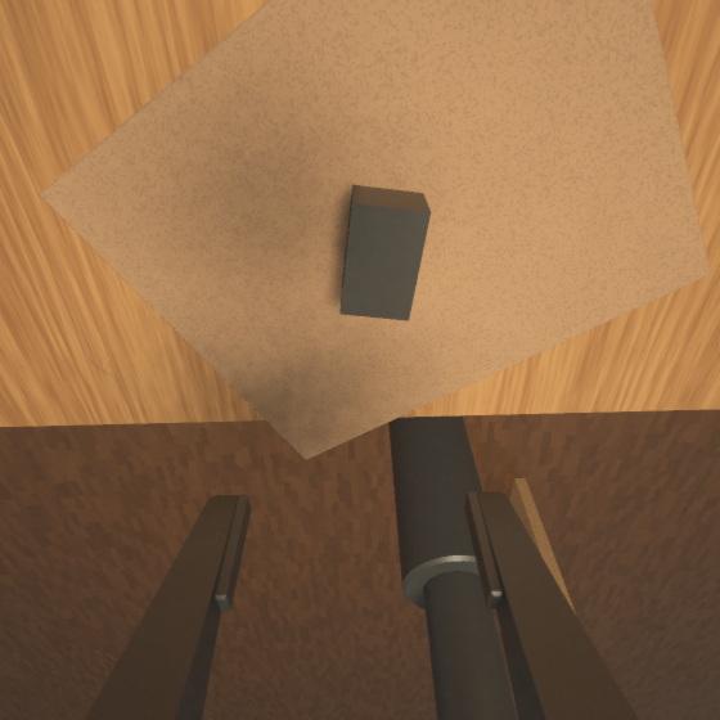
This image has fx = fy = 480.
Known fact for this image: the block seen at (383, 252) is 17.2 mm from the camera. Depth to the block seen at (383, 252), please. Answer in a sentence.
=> It looks closer to 17.2 cm, so I'd double-check that 17.2 mm.
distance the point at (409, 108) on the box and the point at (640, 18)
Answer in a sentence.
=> They're about 7.6 cm apart.
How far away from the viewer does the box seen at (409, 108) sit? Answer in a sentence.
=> It's 16.5 cm away.
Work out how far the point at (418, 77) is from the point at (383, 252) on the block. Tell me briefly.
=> ~5.8 cm
